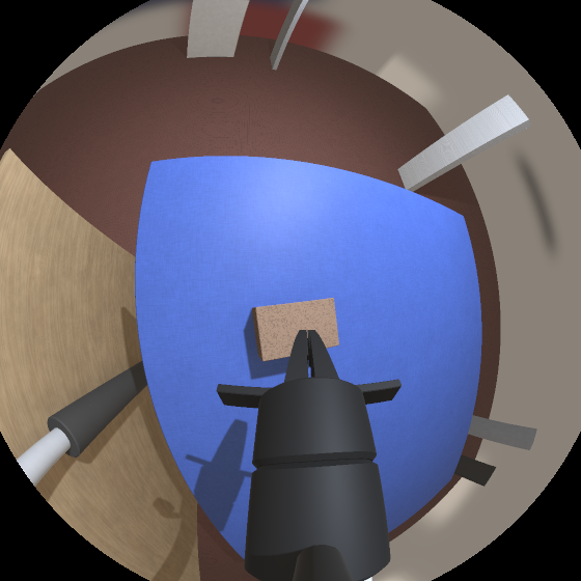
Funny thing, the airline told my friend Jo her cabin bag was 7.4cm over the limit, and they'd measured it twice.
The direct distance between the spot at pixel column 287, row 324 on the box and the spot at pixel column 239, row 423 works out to 17.5cm.
